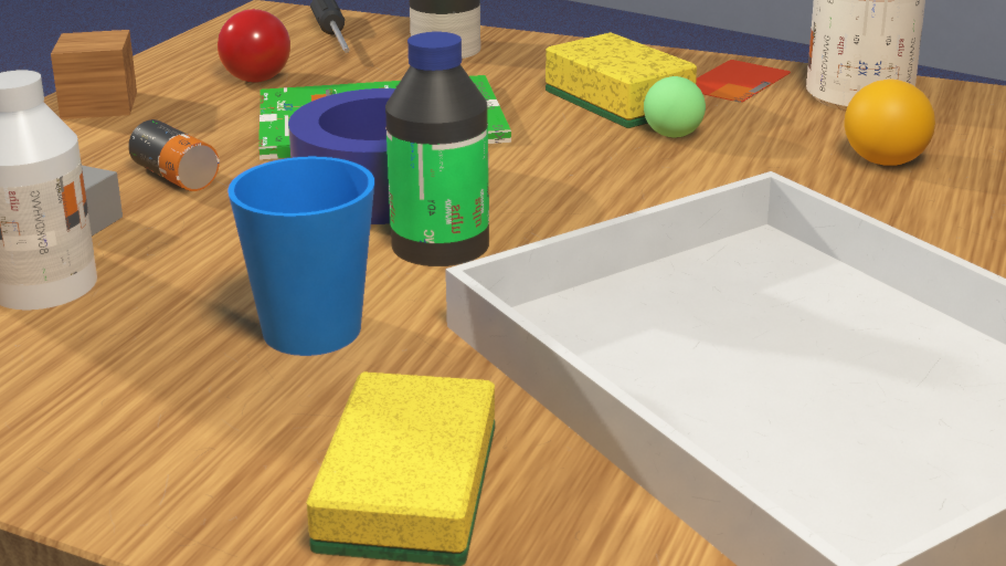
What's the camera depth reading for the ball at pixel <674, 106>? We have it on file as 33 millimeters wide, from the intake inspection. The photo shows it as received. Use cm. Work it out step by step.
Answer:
Real size = 3.3 cm (given)
Edges: (644, 106), (705, 106)
Size in pixels = 705 - 644 = 61 px
Focal length ≈ 1300 px
Distance from the camera = focal length × real size / size in pixels = 1300 × 3.3 / 61 = 70.3 cm
